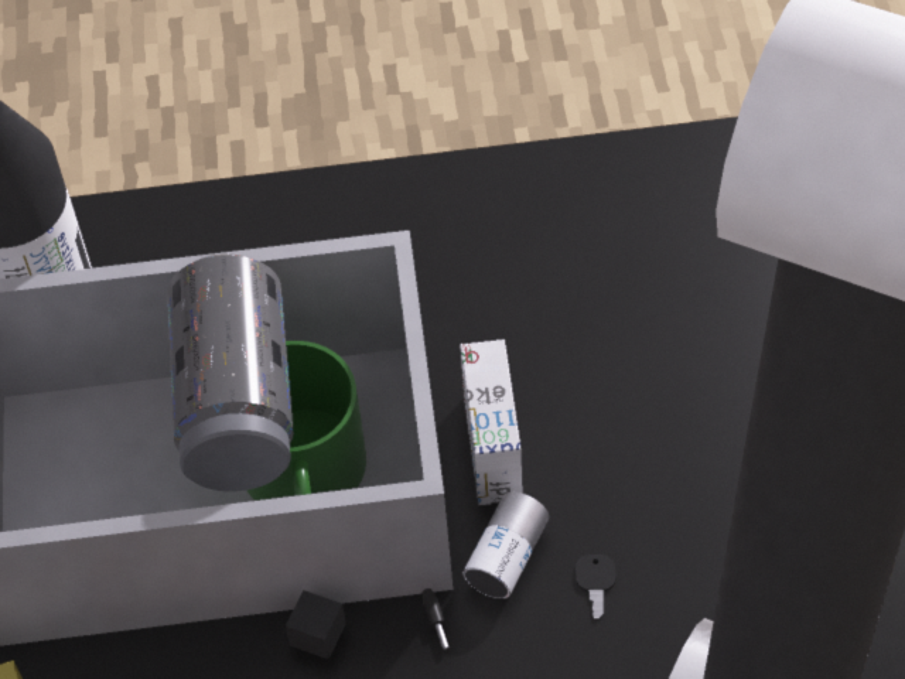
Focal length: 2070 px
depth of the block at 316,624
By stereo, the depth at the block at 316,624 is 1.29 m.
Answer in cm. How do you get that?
Distance ≈ 129.0 cm (your figure)
Answer: 129.0 cm
